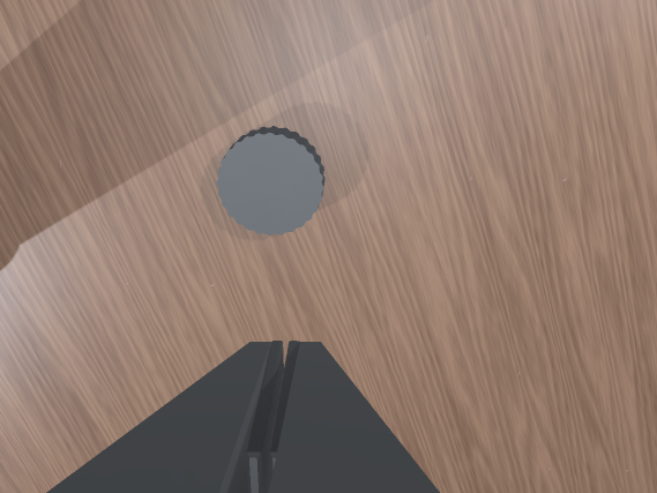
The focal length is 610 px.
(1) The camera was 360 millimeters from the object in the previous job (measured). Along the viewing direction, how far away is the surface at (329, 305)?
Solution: About 389 millimeters.
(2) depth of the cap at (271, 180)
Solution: About 341 millimeters.
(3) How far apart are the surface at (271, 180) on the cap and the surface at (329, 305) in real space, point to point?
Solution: About 94 millimeters.
